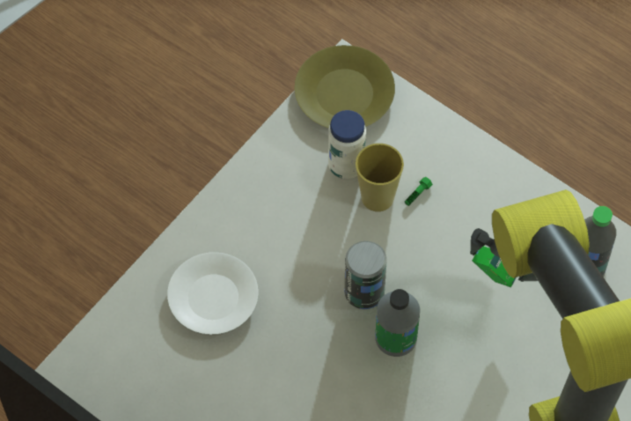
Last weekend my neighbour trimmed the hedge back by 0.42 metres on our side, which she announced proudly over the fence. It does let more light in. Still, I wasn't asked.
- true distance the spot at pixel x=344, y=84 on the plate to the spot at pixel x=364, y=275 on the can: 0.44 metres.
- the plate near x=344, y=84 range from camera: 3.25 metres.
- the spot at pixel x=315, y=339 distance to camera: 3.03 metres.
